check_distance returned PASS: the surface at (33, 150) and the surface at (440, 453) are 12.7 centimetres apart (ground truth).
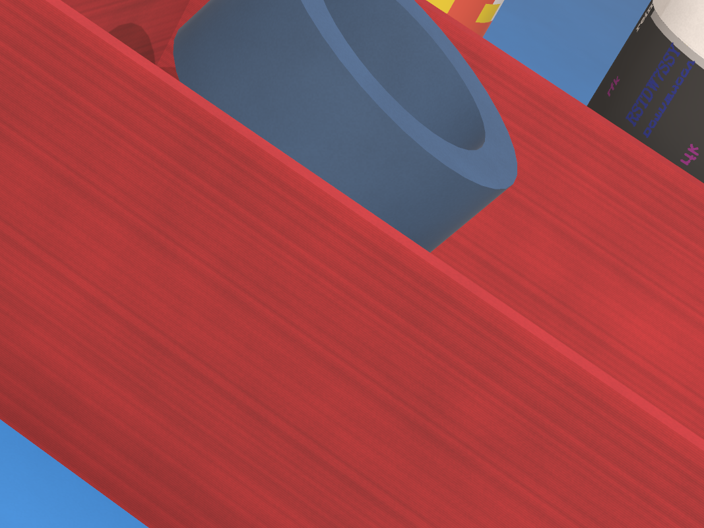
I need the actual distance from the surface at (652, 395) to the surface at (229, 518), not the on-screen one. 18.3 centimetres
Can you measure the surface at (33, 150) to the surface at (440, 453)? 12.7 centimetres
